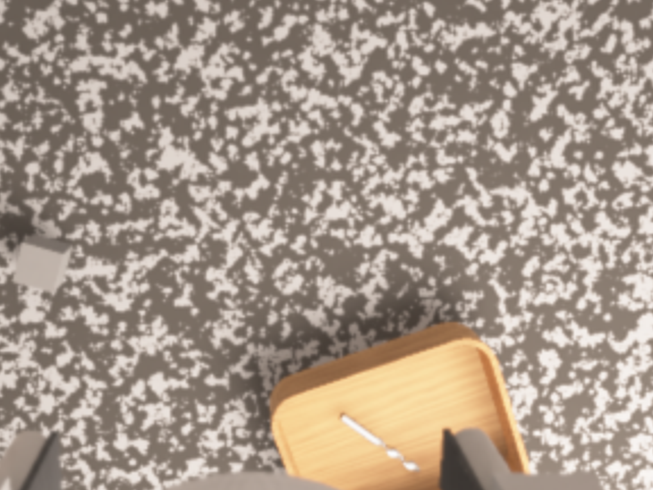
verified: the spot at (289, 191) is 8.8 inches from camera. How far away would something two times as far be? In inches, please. 17.6
